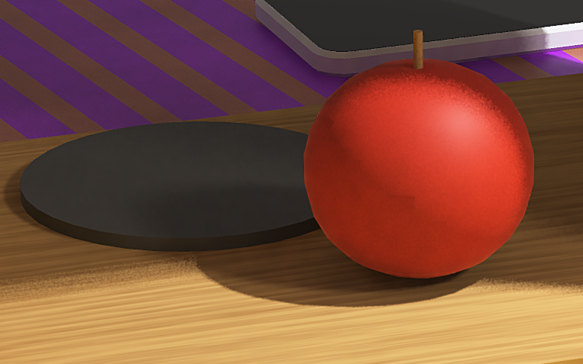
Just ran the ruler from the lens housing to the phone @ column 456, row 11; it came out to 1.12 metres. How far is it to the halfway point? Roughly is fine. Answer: That would be 0.56 metres.
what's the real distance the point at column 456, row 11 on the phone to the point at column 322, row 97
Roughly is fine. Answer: 0.06 metres
